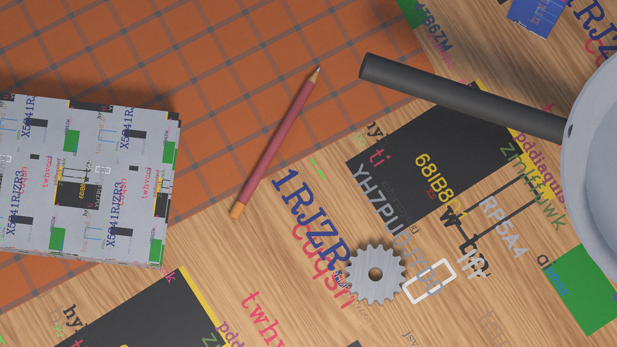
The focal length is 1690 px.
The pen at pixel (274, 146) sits 4.5 feet from the camera.
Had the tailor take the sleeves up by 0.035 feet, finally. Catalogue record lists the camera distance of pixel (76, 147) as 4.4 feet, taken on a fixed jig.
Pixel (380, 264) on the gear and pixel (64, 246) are 0.8 feet apart.
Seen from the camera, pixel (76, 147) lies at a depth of 4.4 feet.
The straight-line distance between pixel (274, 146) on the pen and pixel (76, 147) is 0.5 feet.
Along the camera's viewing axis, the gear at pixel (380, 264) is 4.4 feet out.
